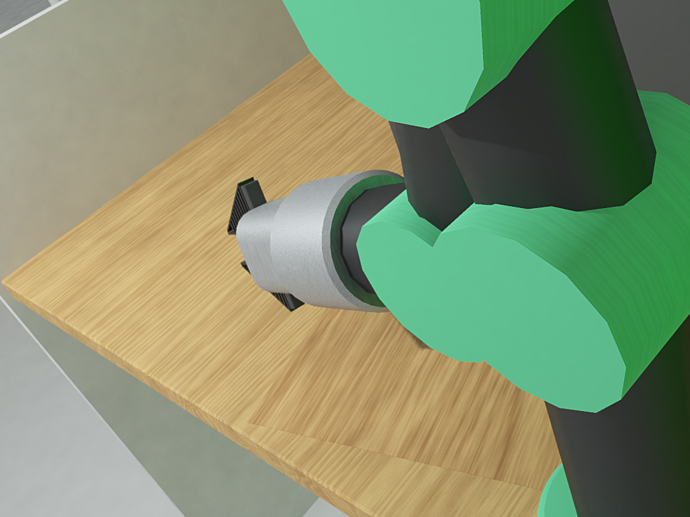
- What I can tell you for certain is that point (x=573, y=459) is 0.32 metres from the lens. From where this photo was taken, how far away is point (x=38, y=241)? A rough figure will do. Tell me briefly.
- 0.97 metres from the camera.
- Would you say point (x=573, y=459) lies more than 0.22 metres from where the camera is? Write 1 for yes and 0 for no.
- 1
